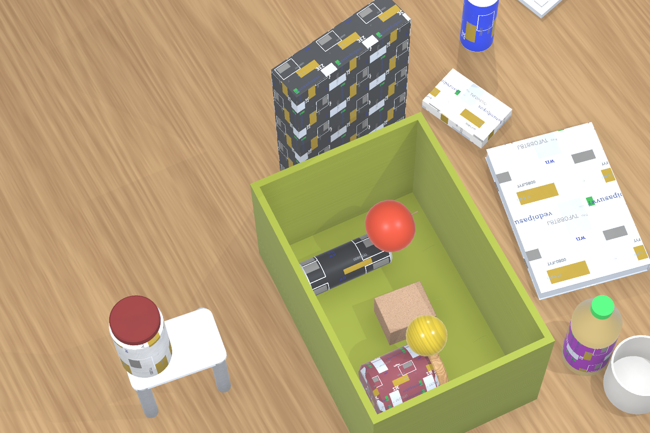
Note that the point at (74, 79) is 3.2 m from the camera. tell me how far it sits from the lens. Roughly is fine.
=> 3.2 m from the camera.
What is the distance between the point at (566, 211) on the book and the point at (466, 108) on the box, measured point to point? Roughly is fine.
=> 0.3 m
